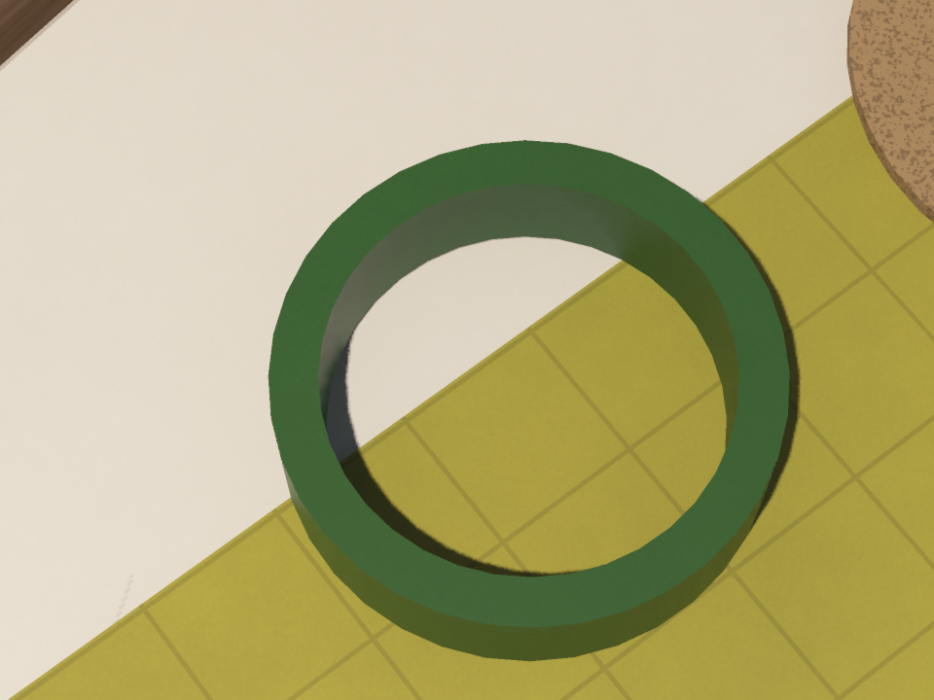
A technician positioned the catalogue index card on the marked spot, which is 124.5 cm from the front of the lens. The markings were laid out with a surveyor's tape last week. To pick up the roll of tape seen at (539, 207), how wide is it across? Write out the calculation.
Depth ~ 42.5 cm
Opposite edges: (282, 461), (783, 336)
Span in the image = sqrt((783 - 282)**2 + (461 - 336)**2) = 516 px
Focal length ~ 2360 px
Physical span = depth * span in the image / focal length = 42.5 * 516 / 2360 = 9.3 cm
